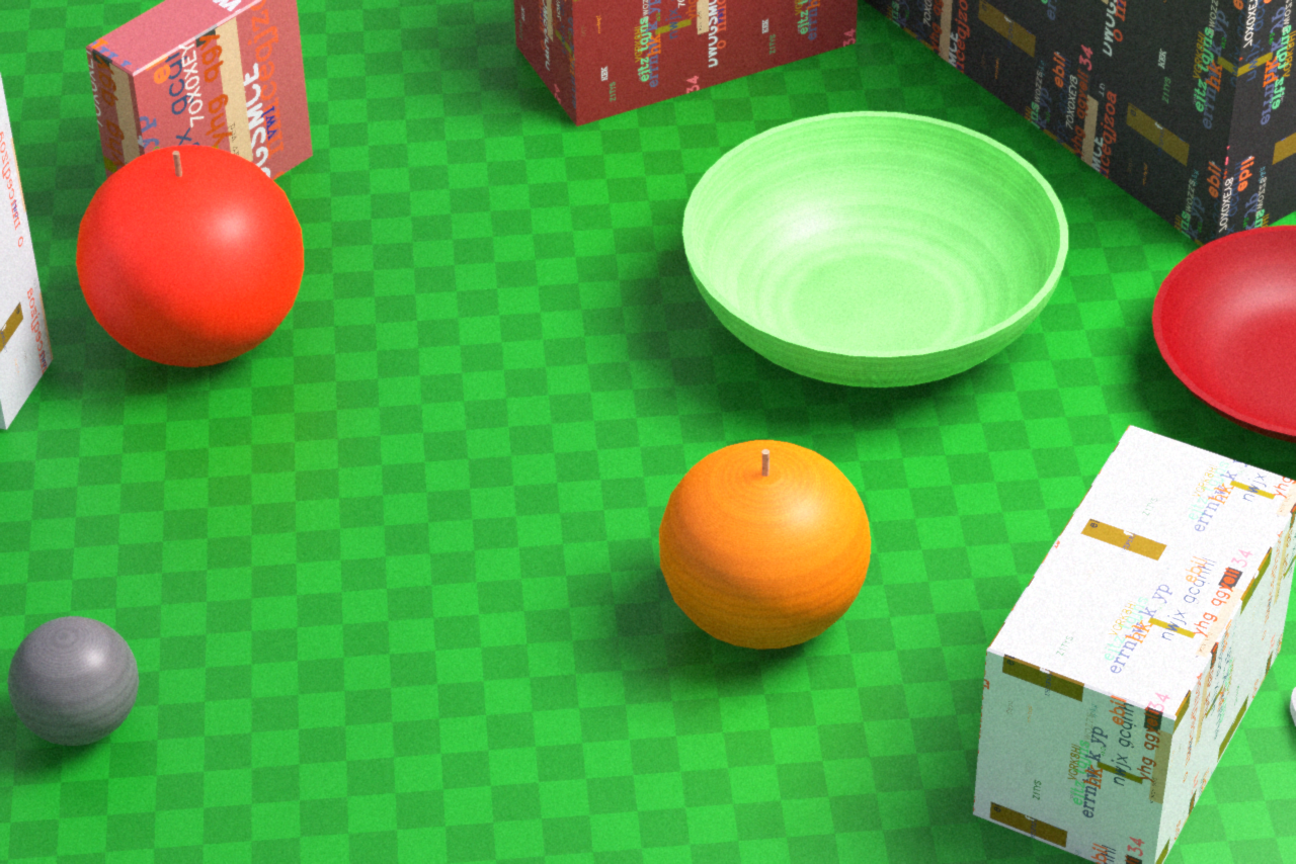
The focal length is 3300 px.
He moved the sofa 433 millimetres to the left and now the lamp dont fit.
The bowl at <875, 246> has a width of 141 millimetres.
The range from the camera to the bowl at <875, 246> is 1279 millimetres.
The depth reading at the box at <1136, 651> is 1019 millimetres.
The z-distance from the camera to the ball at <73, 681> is 1074 millimetres.
